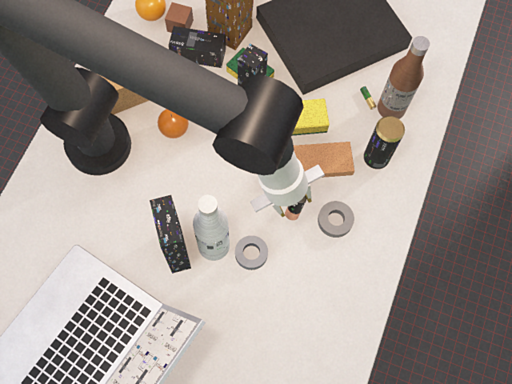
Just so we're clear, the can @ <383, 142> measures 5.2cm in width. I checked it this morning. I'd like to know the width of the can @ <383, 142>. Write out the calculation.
True span = 5.2 cm (from the question)
So the width is 5.2 cm.
